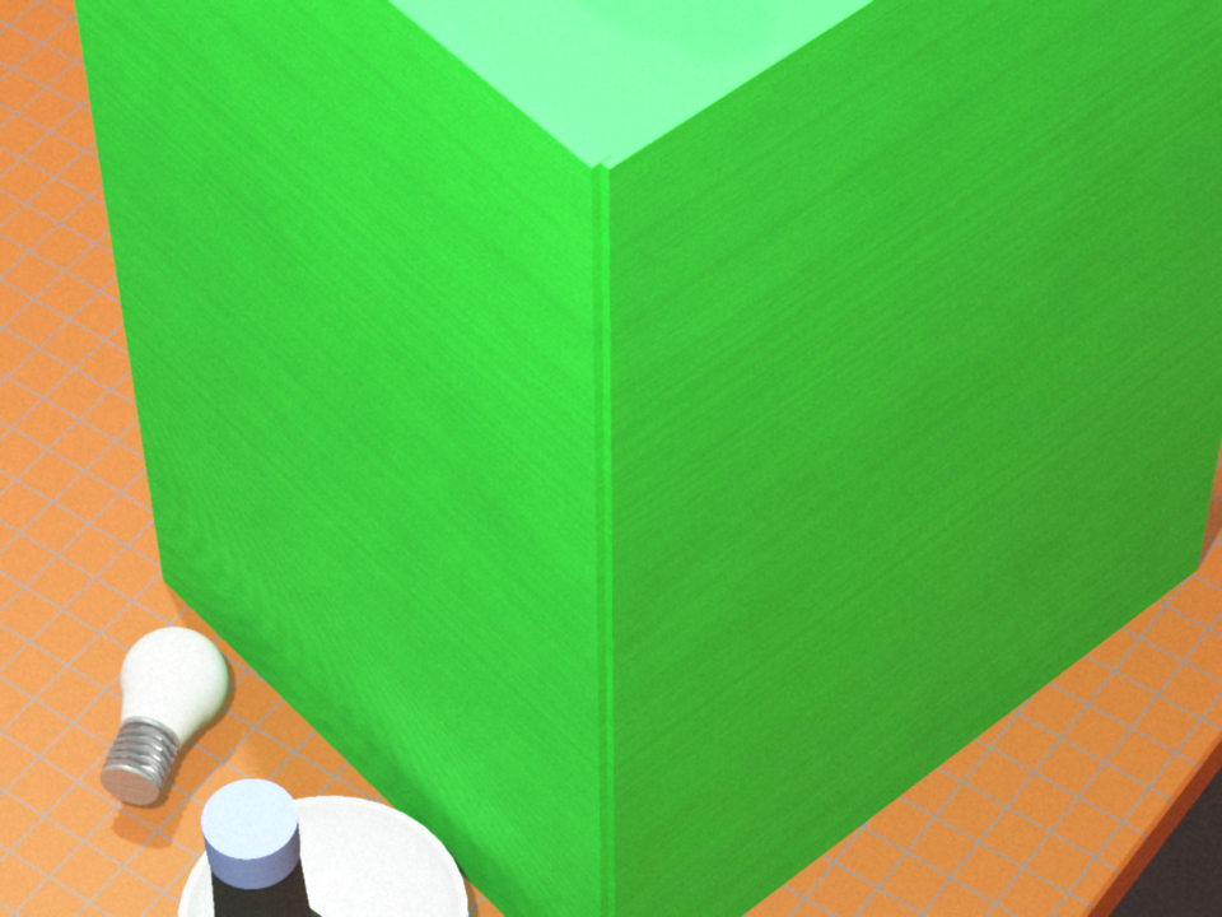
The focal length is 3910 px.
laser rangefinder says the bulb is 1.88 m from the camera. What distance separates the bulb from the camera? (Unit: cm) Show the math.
Depth = 188.0 cm (given)
Answer: 188.0 cm
